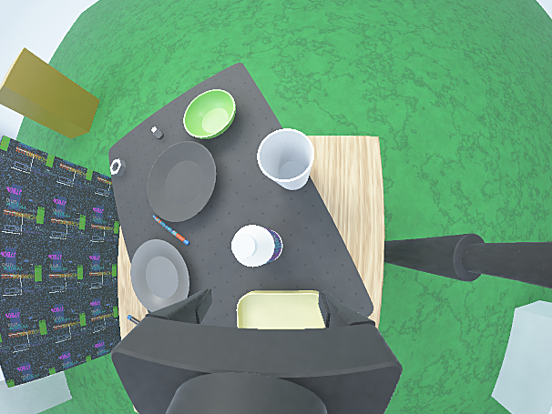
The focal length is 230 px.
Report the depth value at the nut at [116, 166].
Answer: Looks like 495mm.
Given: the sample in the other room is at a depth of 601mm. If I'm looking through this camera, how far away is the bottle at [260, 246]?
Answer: Roughly 295mm from the viewpoint.
